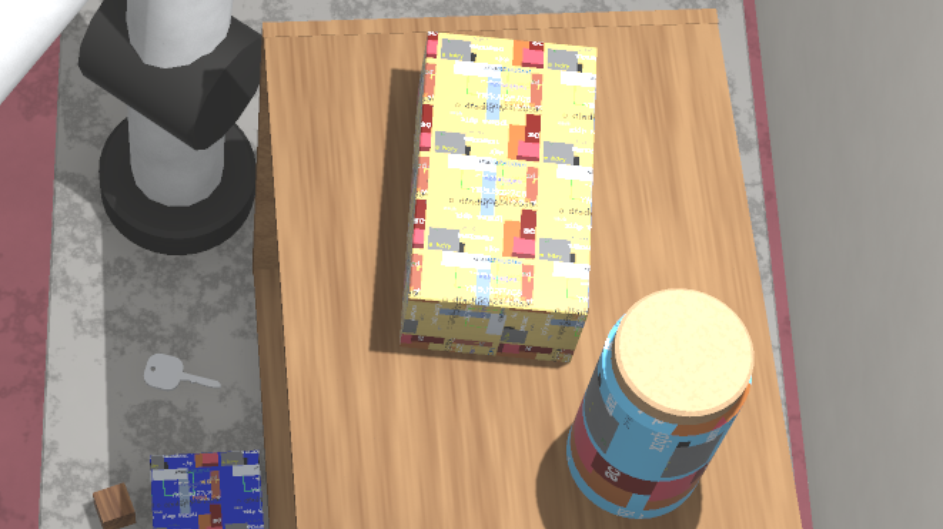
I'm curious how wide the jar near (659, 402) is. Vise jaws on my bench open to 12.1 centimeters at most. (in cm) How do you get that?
Distance ≈ 108.7 cm
Edge pixels: (594, 371), (724, 436)
Size in the image = sqrt((724 - 594)^2 + (436 - 371)^2) = 145 px
Focal length ≈ 2180 px
Real size = distance * size in the image / focal length = 108.7 * 145 / 2180 = 7.2 cm
